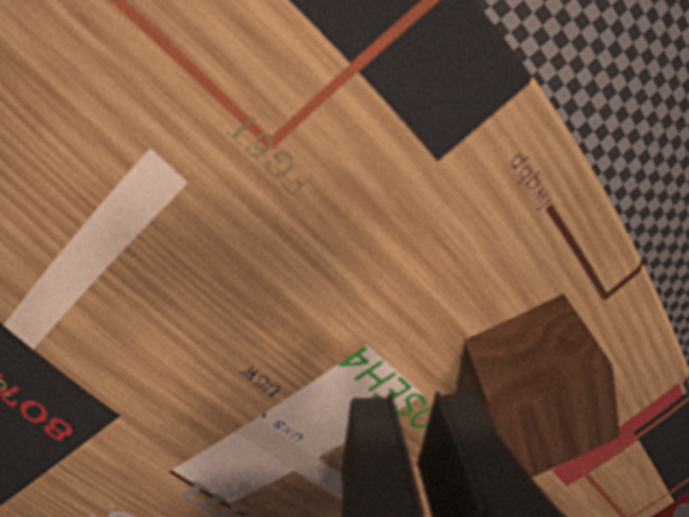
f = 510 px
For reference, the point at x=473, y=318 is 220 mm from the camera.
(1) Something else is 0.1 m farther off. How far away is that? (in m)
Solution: 0.32 m
